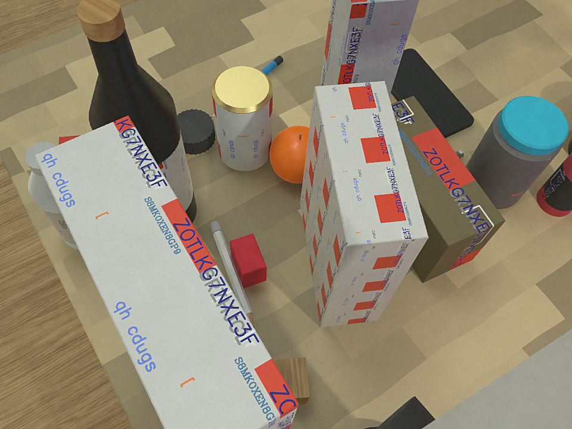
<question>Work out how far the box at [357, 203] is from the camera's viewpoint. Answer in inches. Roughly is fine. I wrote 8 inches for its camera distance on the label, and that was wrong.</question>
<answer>17 inches, roughly.</answer>
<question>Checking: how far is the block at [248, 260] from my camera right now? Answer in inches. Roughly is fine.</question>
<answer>I'd say 23 inches.</answer>
